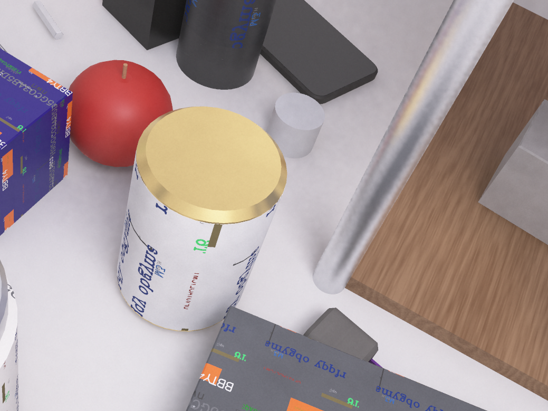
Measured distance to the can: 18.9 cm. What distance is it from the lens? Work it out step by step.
Depth ≈ 18.9 cm (your figure)
No estimate is needed, so the answer is 18.9 cm.
